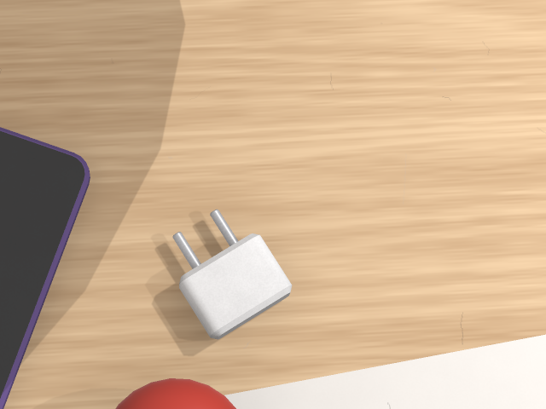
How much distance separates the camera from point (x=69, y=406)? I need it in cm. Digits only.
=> 66.9
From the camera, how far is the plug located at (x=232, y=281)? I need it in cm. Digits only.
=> 66.7
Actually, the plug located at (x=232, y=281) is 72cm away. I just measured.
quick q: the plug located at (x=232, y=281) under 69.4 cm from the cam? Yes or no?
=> no
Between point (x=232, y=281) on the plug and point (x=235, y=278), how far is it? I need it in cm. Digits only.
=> 0.2
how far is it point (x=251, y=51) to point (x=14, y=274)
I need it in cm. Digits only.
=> 15.8
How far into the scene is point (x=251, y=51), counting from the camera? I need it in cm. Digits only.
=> 76.4
